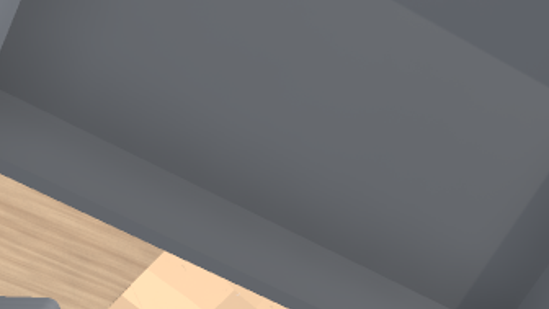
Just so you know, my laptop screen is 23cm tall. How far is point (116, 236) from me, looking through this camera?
39.6cm.

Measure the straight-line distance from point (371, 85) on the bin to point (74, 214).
14.9cm.

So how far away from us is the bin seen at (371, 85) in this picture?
35.6cm.

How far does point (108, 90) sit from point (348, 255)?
13cm.

